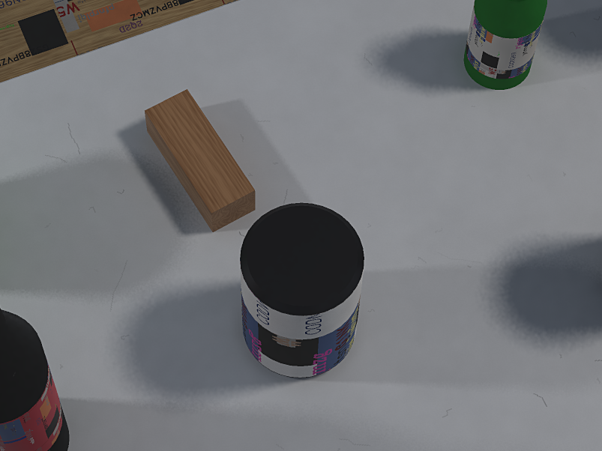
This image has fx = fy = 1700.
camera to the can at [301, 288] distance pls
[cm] About 99.7cm.
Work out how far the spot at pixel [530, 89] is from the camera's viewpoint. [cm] About 118.8cm.
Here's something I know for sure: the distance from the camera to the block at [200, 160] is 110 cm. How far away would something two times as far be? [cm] 220cm.
